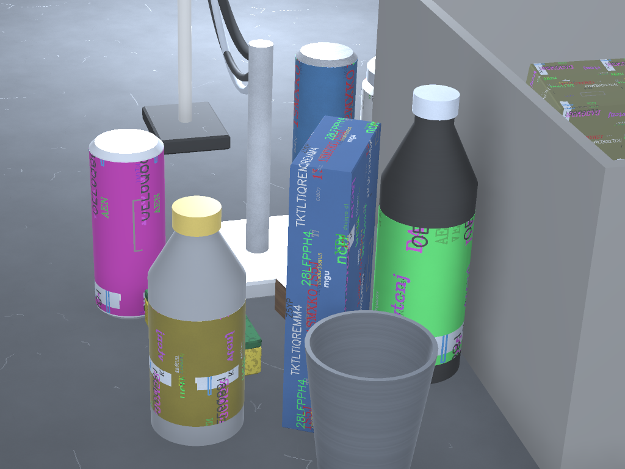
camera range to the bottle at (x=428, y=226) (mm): 866
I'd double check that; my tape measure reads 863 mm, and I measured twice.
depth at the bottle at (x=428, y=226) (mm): 863
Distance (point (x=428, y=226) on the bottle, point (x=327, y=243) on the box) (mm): 93
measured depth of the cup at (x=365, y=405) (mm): 758
